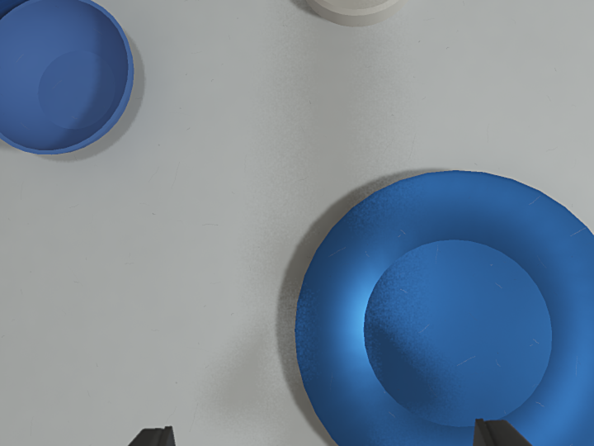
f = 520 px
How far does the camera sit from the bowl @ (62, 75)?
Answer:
15.8 inches
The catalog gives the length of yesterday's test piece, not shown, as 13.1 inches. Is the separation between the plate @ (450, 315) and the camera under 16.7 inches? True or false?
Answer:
True
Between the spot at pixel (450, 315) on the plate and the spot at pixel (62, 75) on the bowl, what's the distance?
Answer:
13.3 inches
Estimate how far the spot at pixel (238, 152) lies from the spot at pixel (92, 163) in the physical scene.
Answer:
4.4 inches
